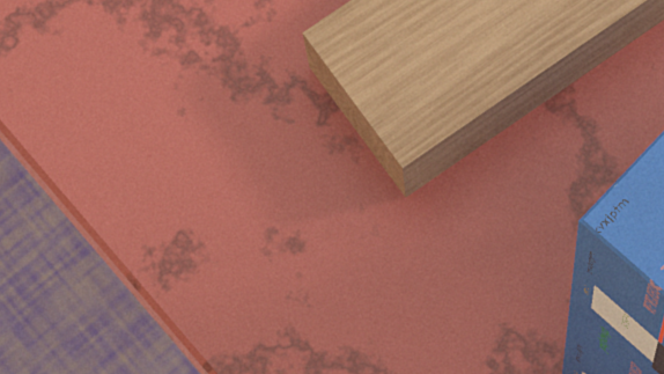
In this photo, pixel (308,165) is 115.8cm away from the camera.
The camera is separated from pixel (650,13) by 114.5cm.
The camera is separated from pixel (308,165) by 115.8cm.
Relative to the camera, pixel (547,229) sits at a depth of 114.5cm.
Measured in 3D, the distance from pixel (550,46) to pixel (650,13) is 5.1cm.
